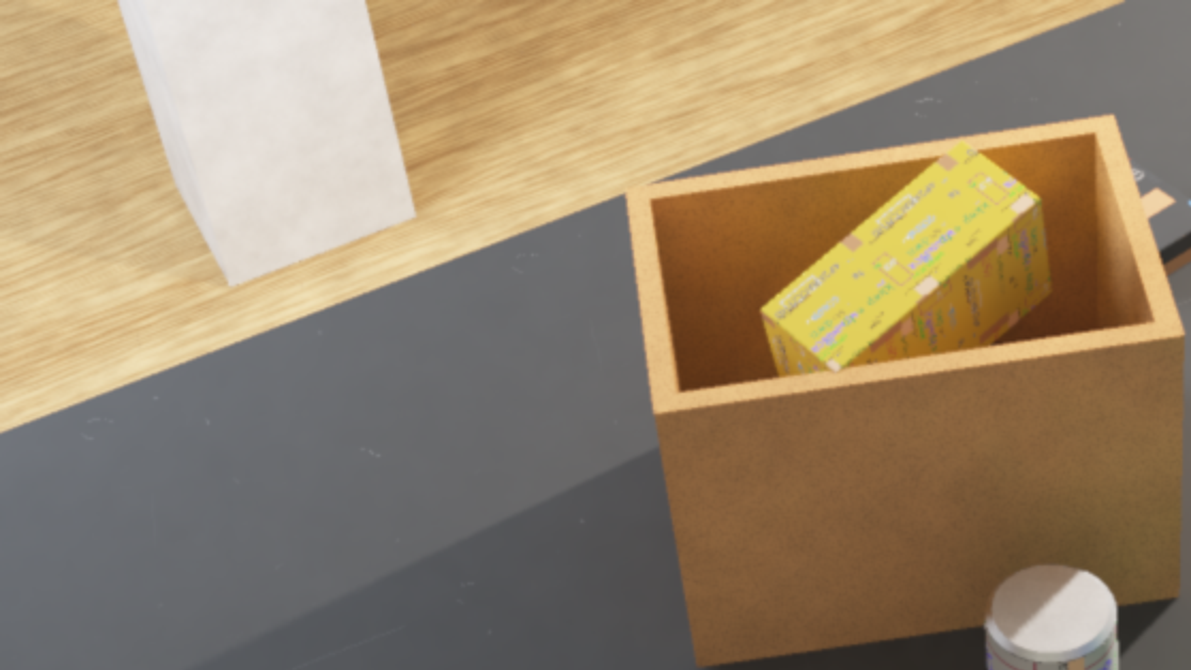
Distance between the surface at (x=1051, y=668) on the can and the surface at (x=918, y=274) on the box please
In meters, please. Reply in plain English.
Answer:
About 0.24 m apart.
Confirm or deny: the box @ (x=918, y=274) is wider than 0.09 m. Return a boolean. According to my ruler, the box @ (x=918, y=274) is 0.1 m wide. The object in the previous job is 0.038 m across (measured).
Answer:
True.
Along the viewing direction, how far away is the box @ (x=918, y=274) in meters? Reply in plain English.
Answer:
1.67 m.
